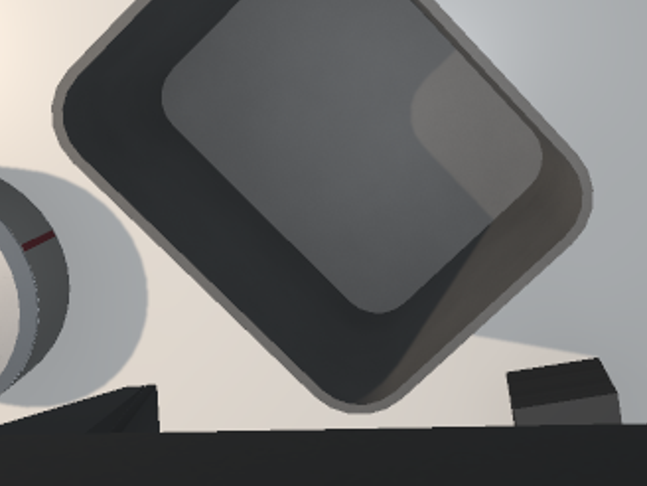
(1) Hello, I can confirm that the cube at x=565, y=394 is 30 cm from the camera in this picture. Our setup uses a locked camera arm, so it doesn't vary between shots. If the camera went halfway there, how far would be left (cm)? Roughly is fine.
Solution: 15 cm.
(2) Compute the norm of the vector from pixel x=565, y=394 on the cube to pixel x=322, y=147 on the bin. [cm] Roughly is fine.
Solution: 12 cm.
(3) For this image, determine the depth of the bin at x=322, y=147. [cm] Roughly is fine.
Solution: 32 cm.
